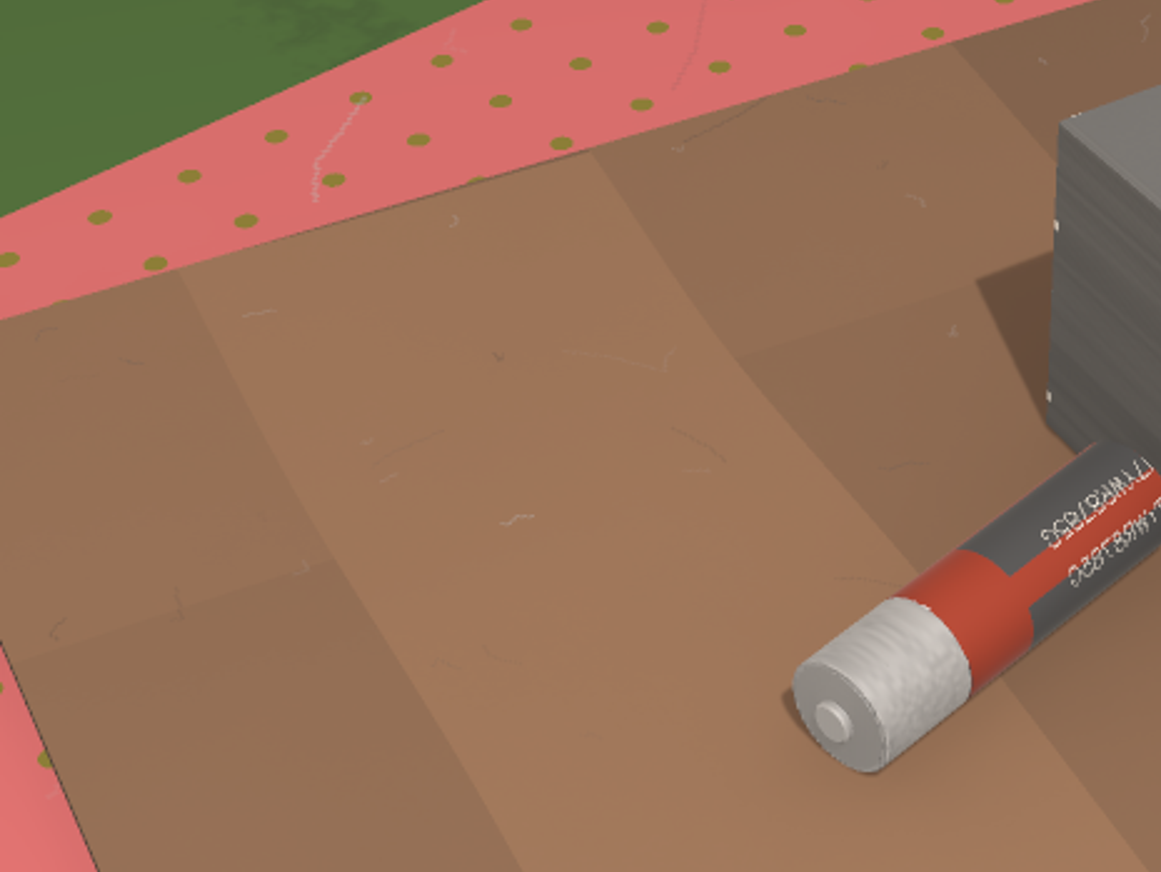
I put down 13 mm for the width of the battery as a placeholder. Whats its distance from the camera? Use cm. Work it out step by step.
Physical size ≈ 1.4 cm
Edges: (947, 553), (1022, 653)
Size in the image = √((1022 − 947)² + (653 − 553)²) = 125 px
Focal length ≈ 3020 px
Distance = focal length × physical size / size in the image = 3020 × 1.4 / 125 = 33.8 cm
